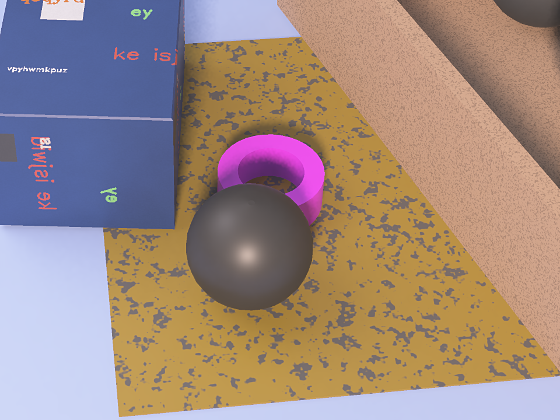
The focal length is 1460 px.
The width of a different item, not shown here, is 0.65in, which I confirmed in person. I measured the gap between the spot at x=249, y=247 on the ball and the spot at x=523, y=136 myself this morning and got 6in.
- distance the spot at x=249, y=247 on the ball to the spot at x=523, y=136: 6in
